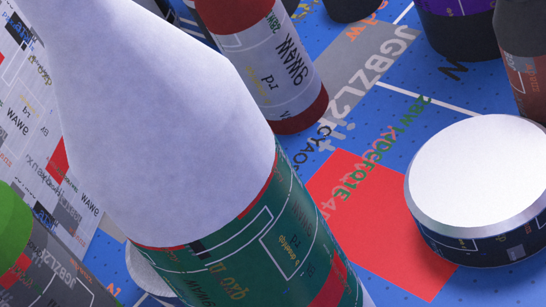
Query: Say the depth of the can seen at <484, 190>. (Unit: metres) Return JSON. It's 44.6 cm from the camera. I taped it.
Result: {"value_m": 0.446}
